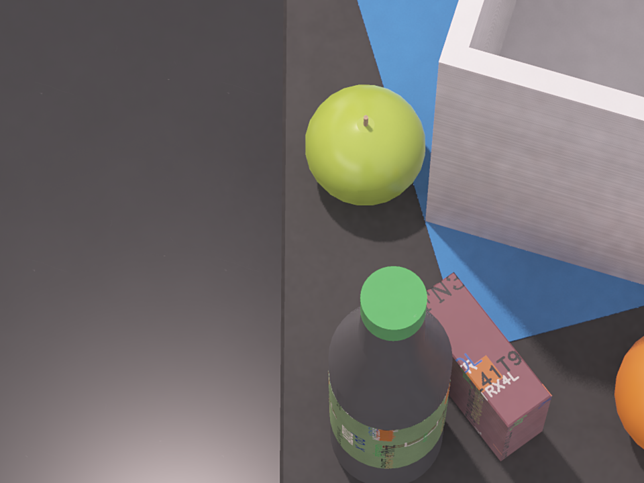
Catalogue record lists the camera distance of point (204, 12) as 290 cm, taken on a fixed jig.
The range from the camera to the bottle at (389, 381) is 153 cm.
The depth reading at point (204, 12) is 290 cm.
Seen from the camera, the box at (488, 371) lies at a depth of 165 cm.
